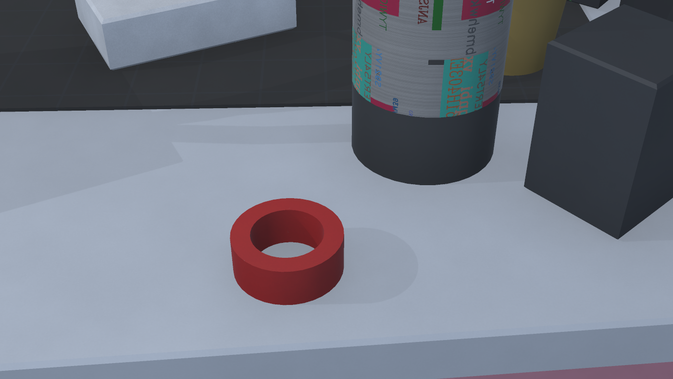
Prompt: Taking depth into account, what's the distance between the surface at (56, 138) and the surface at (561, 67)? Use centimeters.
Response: 26.7 centimeters

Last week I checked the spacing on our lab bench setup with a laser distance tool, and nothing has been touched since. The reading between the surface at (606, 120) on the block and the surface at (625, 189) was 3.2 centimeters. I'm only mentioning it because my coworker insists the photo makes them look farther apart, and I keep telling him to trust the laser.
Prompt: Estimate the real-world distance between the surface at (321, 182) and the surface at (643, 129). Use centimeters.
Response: 15.4 centimeters

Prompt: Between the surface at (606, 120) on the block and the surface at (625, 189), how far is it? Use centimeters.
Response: 3.2 centimeters

